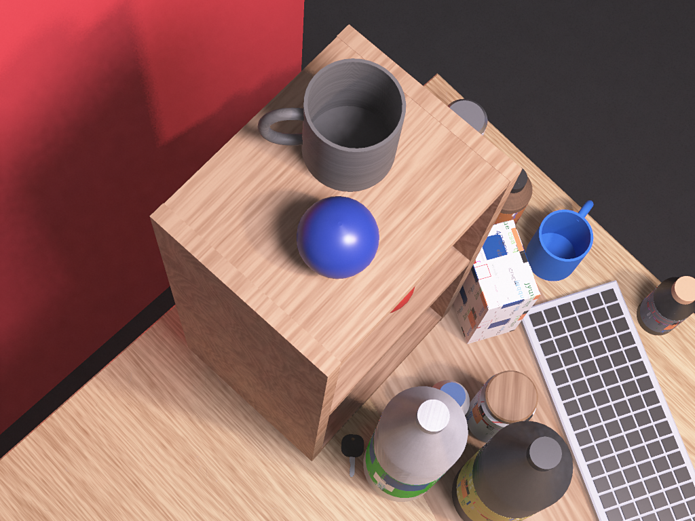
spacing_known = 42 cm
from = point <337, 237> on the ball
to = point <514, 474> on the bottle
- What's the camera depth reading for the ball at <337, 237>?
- 112.6 cm.
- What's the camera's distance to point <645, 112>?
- 301.6 cm.
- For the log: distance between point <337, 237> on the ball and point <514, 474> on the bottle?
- 42 cm.
